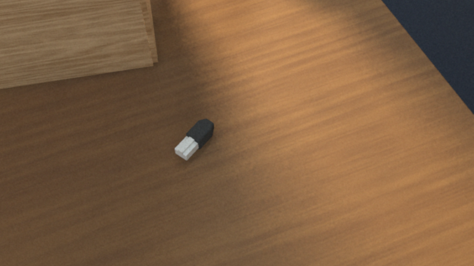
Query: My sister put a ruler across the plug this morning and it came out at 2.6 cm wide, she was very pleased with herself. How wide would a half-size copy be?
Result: 1.3 cm
